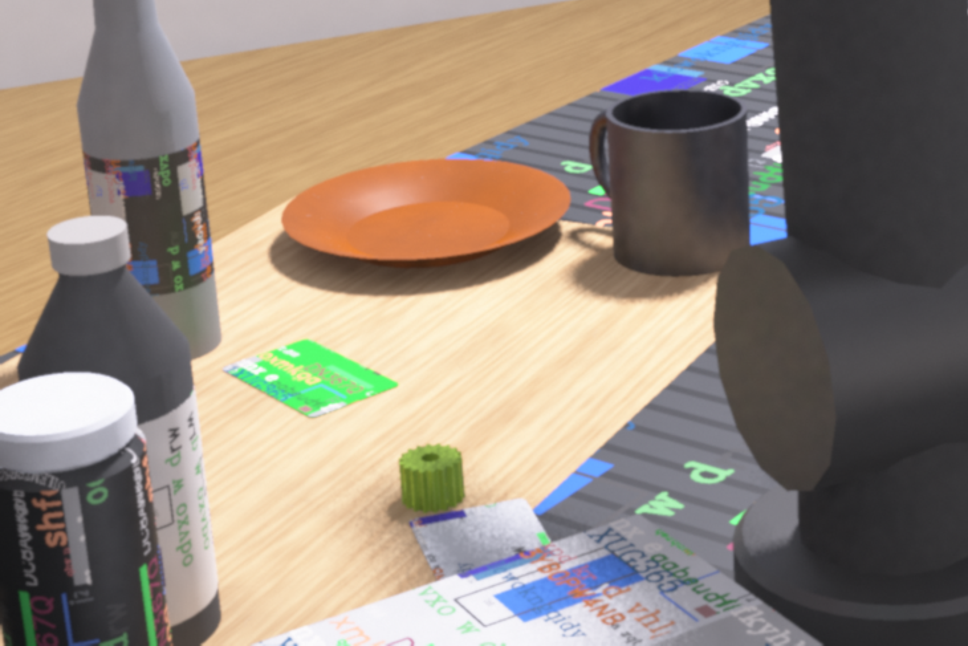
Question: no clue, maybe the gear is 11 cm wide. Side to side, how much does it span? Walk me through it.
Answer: Depth ≈ 100.1 cm
Edge pixels: (401, 480), (463, 475)
Size in the image = sqrt((463 - 401)^2 + (480 - 475)^2) = 62 px
Focal length ≈ 2220 px
Actual size = depth * size in the image / focal length = 100.1 * 62 / 2220 = 2.8 cm
